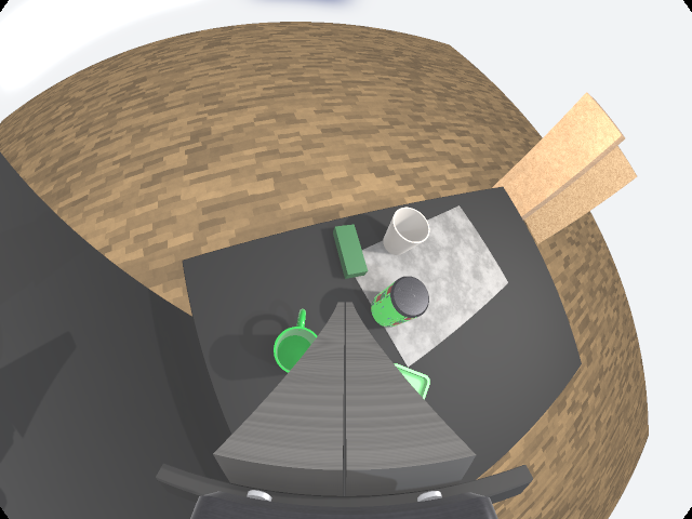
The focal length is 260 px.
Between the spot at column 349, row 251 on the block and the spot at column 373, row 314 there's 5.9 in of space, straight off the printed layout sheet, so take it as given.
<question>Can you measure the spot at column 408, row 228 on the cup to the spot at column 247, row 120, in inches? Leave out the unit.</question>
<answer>84.3</answer>
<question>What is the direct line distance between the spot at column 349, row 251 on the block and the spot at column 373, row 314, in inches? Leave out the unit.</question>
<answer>5.9</answer>
